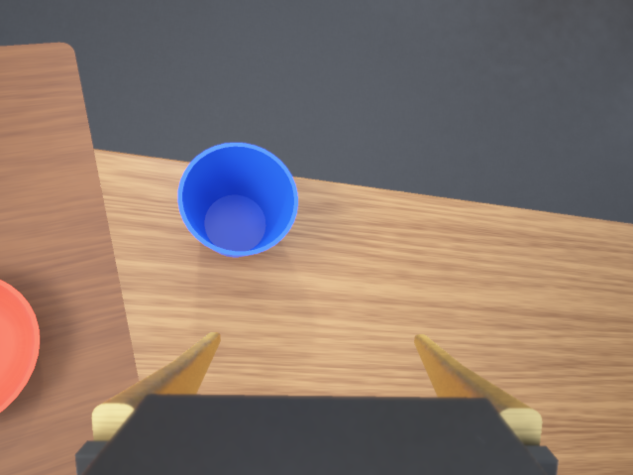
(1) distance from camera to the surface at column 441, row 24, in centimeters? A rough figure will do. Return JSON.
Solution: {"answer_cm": 153}
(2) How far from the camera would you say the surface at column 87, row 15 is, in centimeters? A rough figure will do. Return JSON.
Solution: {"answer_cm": 120}
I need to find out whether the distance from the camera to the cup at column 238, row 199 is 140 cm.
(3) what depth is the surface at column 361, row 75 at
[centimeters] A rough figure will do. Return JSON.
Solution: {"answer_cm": 139}
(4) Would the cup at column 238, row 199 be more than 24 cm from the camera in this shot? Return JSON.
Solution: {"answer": true}
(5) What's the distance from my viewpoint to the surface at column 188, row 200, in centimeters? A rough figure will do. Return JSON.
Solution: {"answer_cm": 29}
